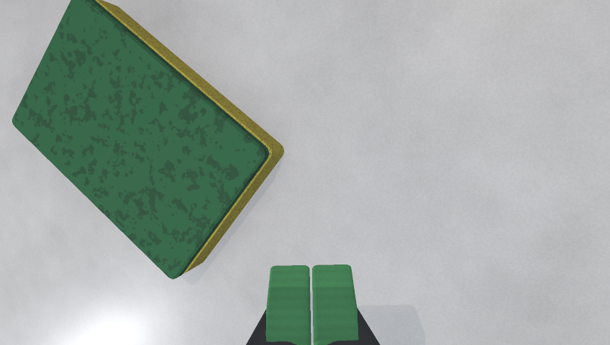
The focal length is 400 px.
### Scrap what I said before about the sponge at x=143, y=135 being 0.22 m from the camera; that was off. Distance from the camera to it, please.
It's 0.171 m away.

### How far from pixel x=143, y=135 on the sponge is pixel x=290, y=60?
Just about 0.07 m.

